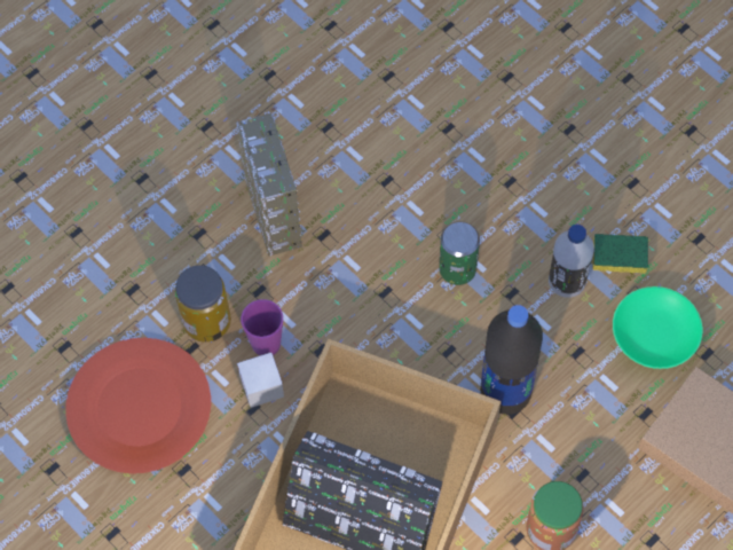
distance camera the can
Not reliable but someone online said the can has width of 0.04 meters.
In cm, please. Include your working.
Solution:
True size ≈ 6.5 cm
Edge pixels: (439, 252), (478, 254)
Apparent size = √((478 - 439)² + (254 - 252)²) = 39 px
Focal length ≈ 1750 px
Depth = focal length · true size / apparent size = 1750 · 6.5 / 39 = 291.7 cm
